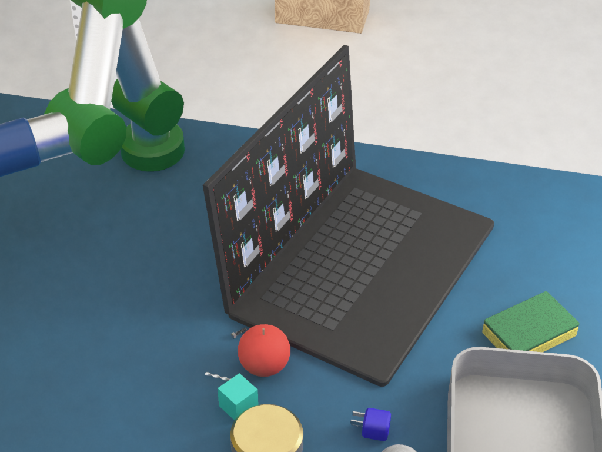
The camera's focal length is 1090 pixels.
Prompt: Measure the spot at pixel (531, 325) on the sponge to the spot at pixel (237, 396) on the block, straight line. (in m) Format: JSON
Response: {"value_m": 0.39}

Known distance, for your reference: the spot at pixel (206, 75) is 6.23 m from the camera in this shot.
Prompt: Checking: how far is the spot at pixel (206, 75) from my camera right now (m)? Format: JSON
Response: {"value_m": 6.23}

